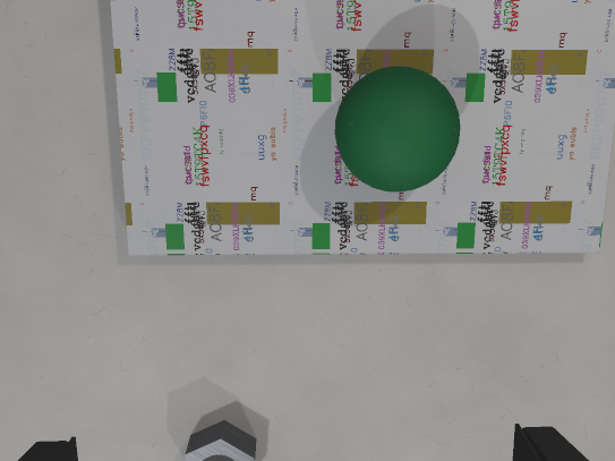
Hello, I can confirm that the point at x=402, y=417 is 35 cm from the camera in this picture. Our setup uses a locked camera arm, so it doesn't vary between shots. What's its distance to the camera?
35 cm
